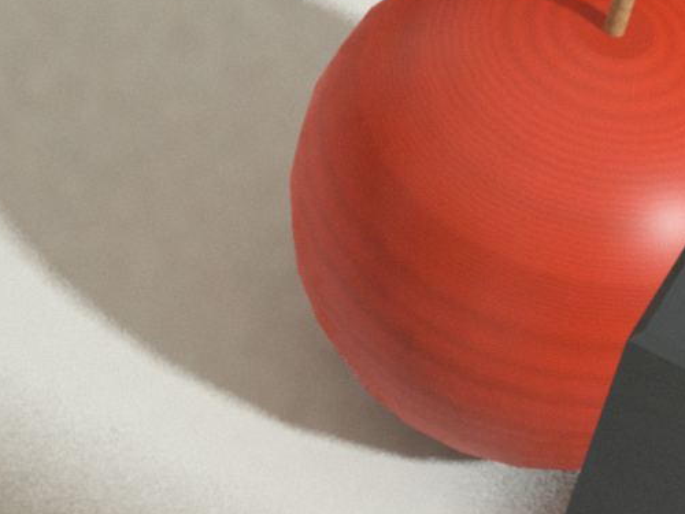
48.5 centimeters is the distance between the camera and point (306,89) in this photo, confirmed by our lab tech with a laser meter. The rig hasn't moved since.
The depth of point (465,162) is 40.8 centimeters.
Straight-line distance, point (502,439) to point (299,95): 7.9 centimeters.
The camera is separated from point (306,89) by 48.5 centimeters.
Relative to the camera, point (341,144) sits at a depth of 41.9 centimeters.
